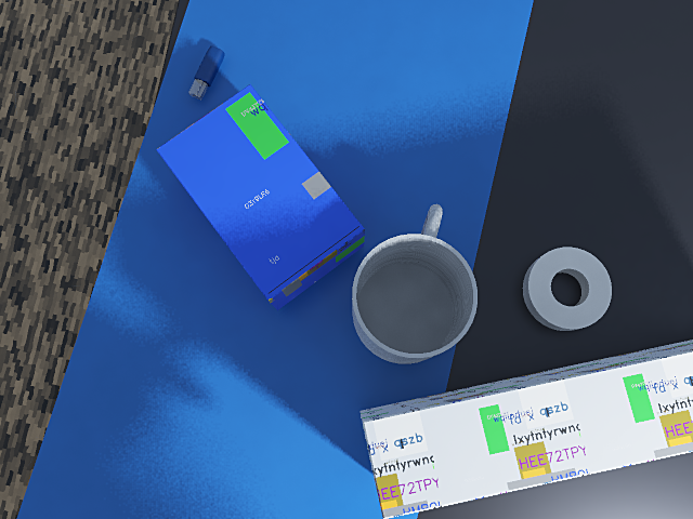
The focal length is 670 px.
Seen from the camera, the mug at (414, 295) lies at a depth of 57 cm.
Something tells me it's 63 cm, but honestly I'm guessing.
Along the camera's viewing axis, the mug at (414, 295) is 57 cm out.
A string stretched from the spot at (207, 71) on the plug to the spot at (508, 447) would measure 42 cm.
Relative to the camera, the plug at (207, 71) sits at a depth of 60 cm.
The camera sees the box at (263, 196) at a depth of 53 cm.
